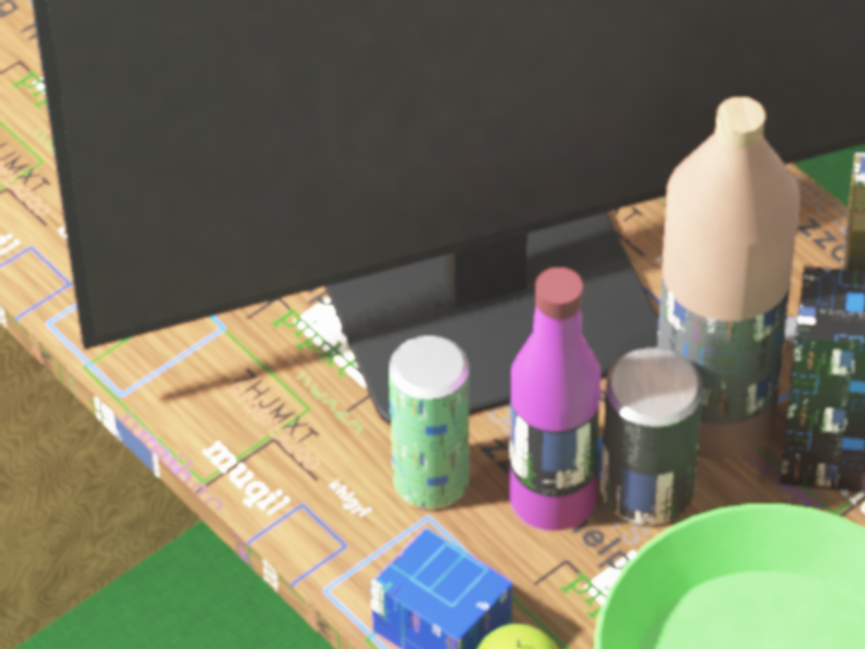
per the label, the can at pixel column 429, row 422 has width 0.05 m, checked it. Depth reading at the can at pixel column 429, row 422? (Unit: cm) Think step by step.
Actual span: about 5.0 cm (from the question)
Edges: (392, 422), (468, 422)
Span in the image = 468 - 392 = 76 px
Focal length: about 3420 px
Depth = focal length * actual span / span in the image = 3420 * 5.0 / 76 = 225.0 cm
